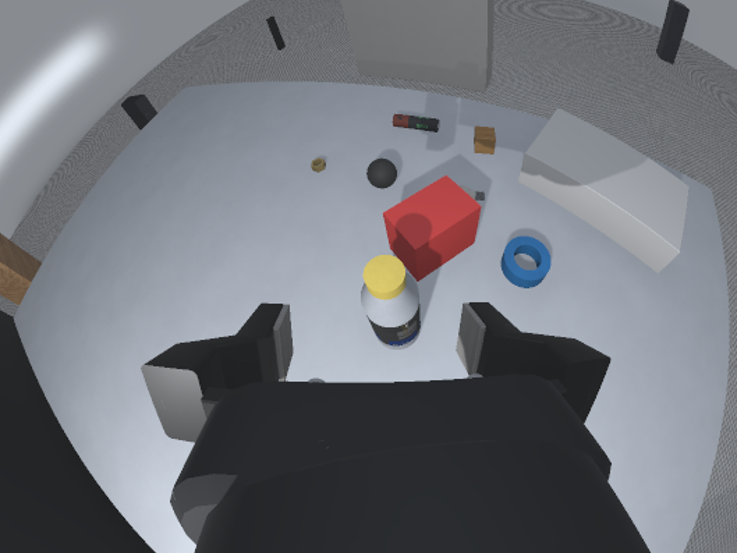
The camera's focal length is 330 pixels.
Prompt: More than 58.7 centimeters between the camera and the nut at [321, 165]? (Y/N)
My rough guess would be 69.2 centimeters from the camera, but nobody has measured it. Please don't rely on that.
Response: N.

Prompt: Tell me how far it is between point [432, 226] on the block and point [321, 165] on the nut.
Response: 22.6 centimeters.

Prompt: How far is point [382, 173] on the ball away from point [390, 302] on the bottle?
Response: 21.4 centimeters.

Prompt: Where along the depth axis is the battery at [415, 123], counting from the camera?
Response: 46 centimeters.

